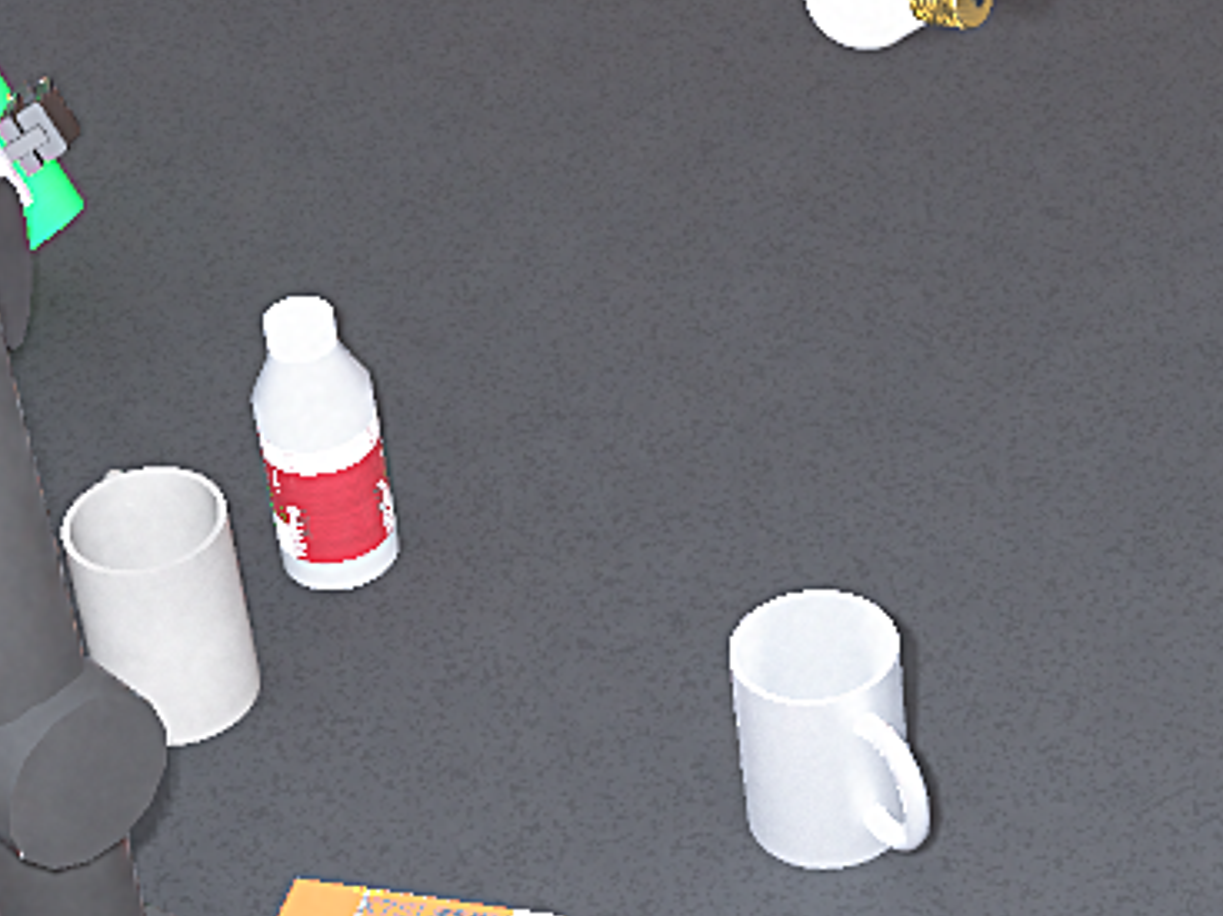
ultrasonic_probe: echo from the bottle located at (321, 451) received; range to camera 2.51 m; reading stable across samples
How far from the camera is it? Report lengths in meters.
2.51 m
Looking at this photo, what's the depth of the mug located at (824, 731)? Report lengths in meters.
2.29 m
